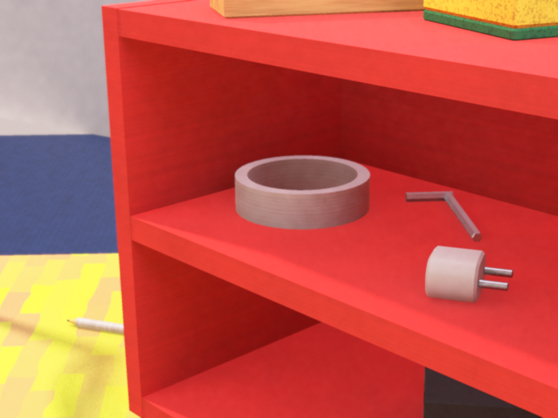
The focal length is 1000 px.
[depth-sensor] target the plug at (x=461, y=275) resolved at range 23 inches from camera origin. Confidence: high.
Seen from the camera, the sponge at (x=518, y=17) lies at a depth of 21.7 inches.
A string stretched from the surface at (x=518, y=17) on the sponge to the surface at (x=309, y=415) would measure 14.4 inches.
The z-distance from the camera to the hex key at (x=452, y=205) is 29.7 inches.
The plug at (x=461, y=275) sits 23 inches from the camera.
